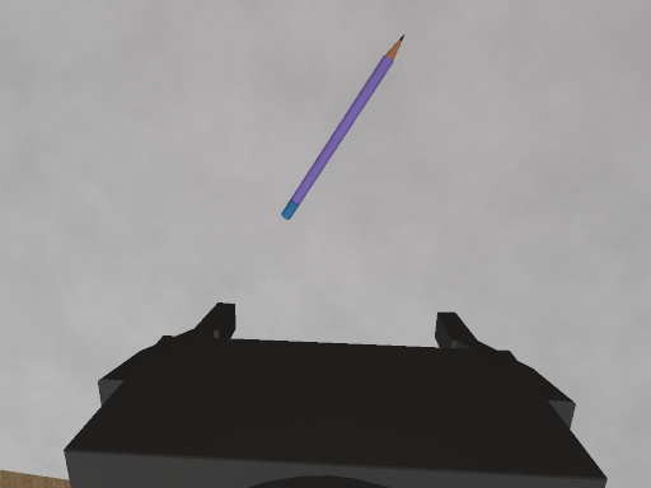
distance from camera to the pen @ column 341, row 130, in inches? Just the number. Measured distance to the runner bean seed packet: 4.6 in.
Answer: 10.4
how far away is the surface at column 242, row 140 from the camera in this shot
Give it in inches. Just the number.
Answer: 10.9
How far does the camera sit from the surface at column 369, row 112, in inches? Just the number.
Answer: 10.6
